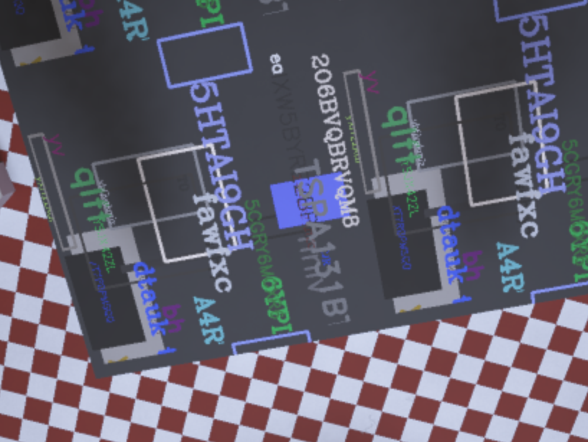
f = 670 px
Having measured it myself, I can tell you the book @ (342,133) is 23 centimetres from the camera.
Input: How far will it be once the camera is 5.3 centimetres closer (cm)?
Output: 17.7 centimetres
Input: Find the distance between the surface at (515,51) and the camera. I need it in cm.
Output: Approximately 22 centimetres
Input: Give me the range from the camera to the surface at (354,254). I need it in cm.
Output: Approximately 24 centimetres
